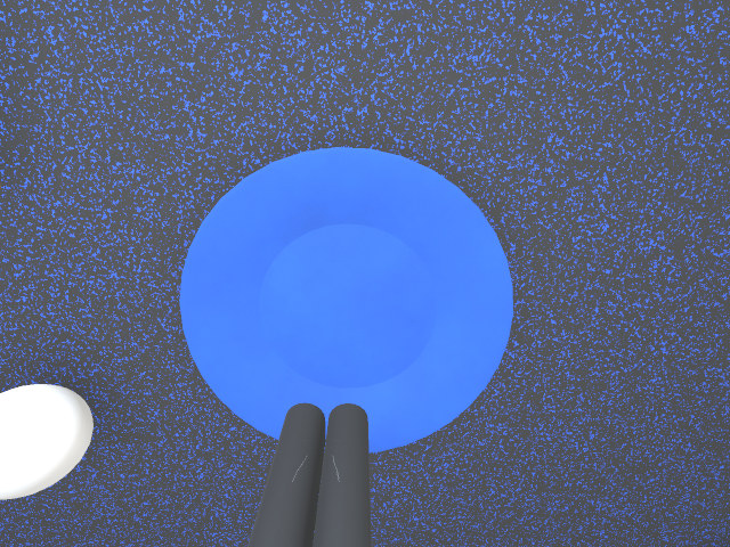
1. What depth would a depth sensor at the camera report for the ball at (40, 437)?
About 0.215 m.
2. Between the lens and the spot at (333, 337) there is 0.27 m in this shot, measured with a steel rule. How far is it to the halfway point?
0.135 m.
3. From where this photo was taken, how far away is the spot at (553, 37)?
About 0.217 m.
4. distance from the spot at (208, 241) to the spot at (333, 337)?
About 0.109 m.
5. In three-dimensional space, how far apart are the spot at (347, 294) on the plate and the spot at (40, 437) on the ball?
About 0.216 m.
